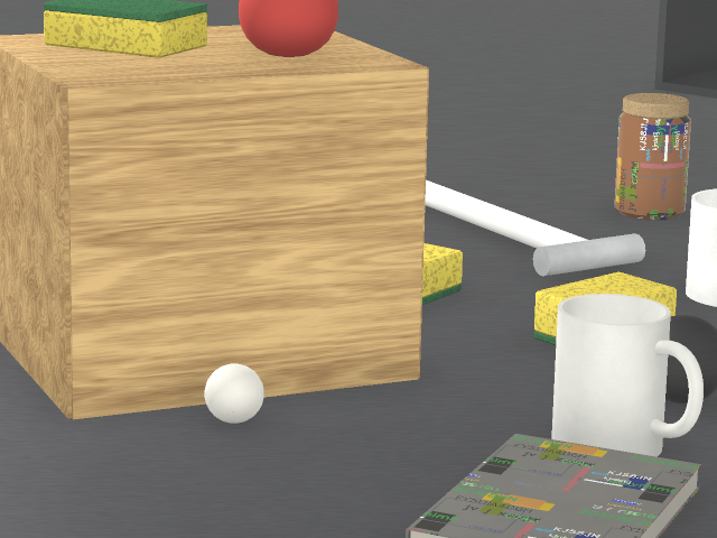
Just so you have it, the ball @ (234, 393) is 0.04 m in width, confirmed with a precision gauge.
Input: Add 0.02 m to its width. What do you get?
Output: It works out to 0.06 m.
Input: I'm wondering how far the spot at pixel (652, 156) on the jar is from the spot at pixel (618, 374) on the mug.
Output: It comes to 0.68 m.
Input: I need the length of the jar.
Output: 0.12 m.
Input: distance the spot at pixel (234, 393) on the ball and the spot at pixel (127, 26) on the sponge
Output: It comes to 0.28 m.
